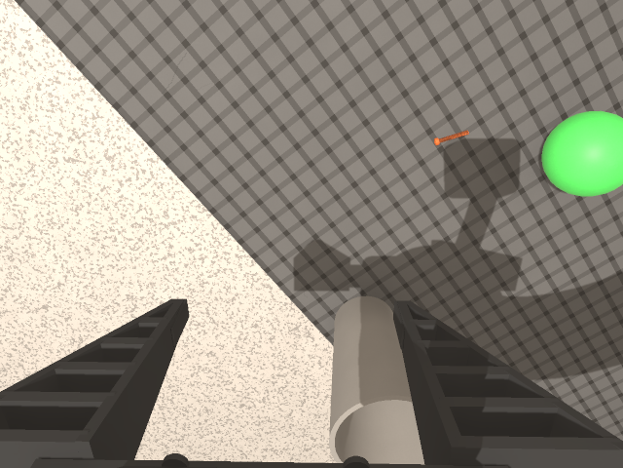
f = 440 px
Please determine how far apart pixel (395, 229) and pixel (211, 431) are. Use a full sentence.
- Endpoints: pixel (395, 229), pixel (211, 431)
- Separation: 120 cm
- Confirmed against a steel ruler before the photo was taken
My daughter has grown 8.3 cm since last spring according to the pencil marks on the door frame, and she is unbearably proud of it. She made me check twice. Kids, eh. A string stretched from pixel (395, 229) to pixel (211, 431) would measure 120 cm.
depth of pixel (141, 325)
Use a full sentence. Measured from the camera, pixel (141, 325) is 13.3 cm away.
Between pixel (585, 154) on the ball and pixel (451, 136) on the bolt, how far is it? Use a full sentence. Taking depth into account, pixel (451, 136) on the bolt and pixel (585, 154) on the ball are 7.2 cm apart.
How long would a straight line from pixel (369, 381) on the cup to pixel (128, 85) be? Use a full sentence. The vector from pixel (369, 381) on the cup to pixel (128, 85) has a length of 21.7 cm.
